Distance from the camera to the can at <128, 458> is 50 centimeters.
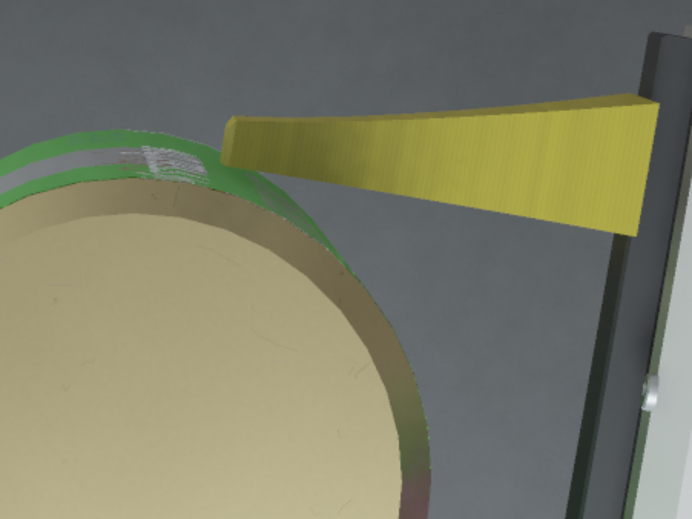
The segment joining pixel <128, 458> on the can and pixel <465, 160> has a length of 7.4 centimeters.
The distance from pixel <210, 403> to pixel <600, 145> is 7.4 centimeters.
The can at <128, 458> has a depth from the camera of 50 centimeters.
